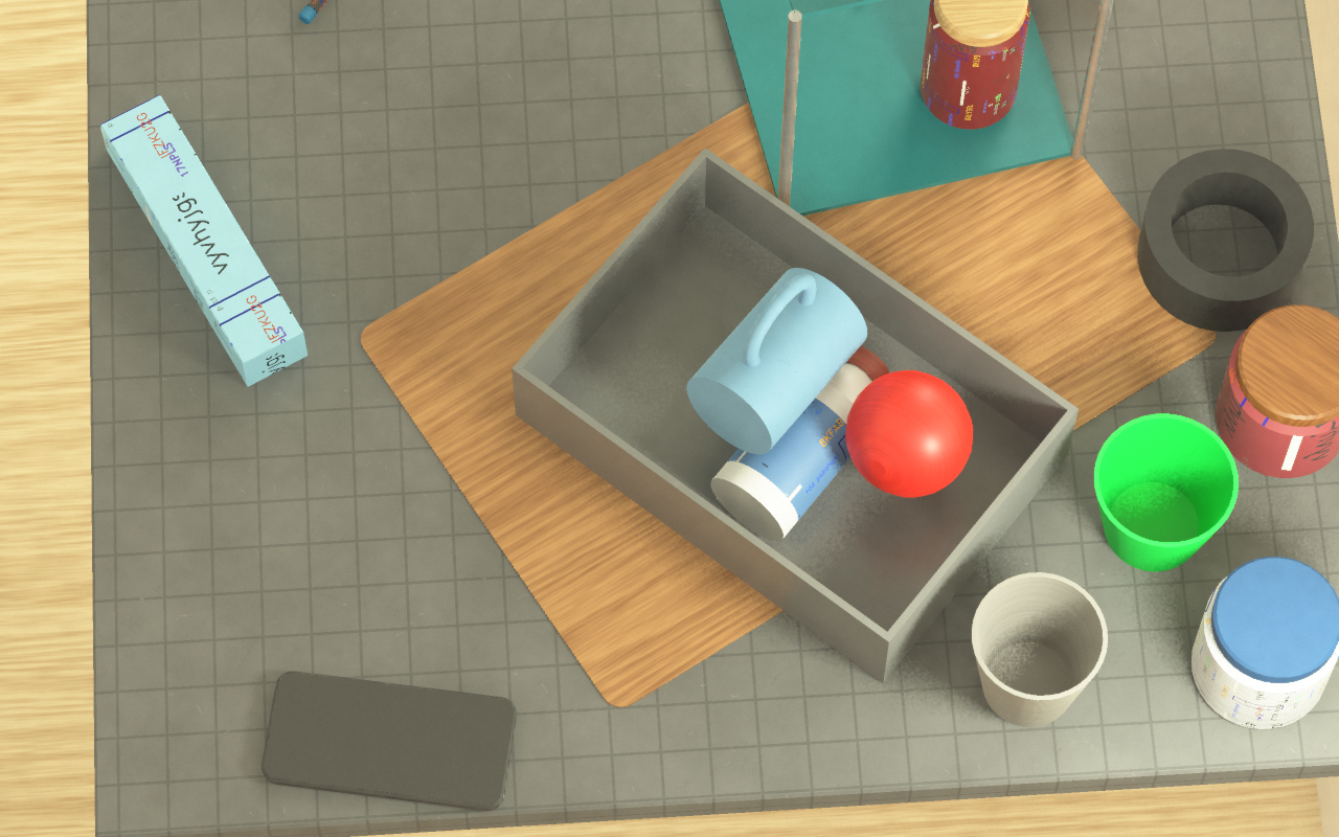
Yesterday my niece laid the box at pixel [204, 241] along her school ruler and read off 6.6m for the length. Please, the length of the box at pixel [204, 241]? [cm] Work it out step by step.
6.6m can't be right, so I'll go by the picture.
Depth ≈ 276.2 cm
Opposite edges: (127, 111), (281, 369)
Span in pixels = sqrt((281 - 127)^2 + (369 - 111)^2) = 300 px
Focal length ≈ 4200 px
True span = depth * span in pixels / focal length = 276.2 * 300 / 4200 = 19.7 cm
